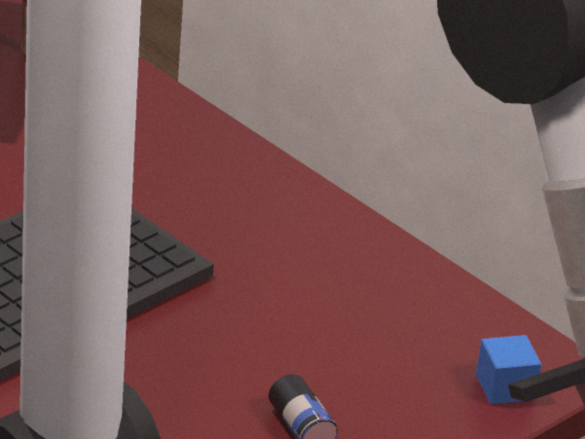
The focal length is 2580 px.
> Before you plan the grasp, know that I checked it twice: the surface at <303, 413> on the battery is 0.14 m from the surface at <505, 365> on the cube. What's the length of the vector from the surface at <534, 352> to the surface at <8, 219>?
0.38 m
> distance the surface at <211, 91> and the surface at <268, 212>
It comes to 0.51 m.
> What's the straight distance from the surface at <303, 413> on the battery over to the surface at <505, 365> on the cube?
Straight line: 0.14 m.
